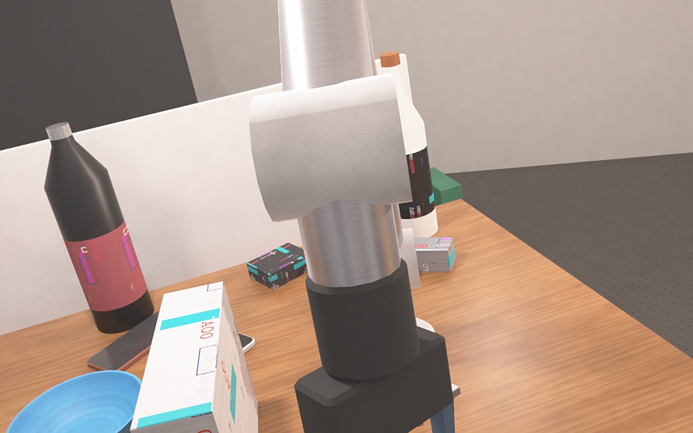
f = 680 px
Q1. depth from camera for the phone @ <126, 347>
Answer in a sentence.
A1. The camera depth at the phone @ <126, 347> is 37.3 inches.

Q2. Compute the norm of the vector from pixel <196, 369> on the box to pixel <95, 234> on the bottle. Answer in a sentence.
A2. The 3D distance between pixel <196, 369> on the box and pixel <95, 234> on the bottle comes to 17.1 inches.

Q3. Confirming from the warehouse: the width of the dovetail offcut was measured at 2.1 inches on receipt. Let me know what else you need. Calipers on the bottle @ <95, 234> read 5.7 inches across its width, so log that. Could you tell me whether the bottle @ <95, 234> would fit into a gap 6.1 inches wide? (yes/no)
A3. yes

